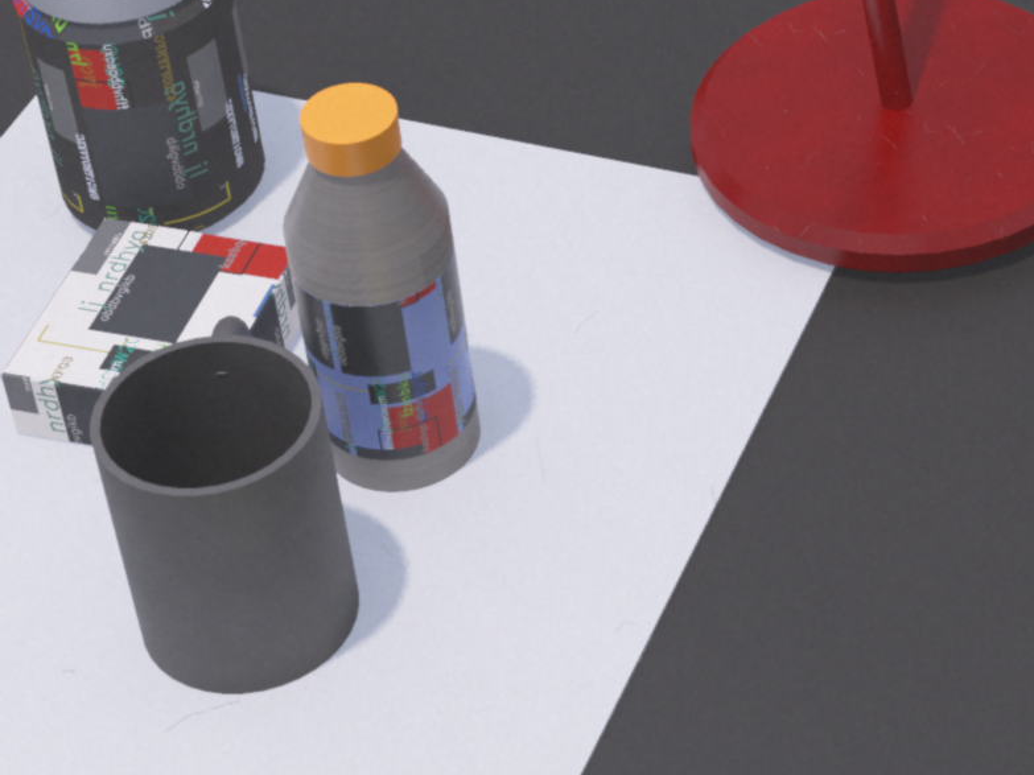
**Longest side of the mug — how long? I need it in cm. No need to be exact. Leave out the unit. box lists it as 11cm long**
11

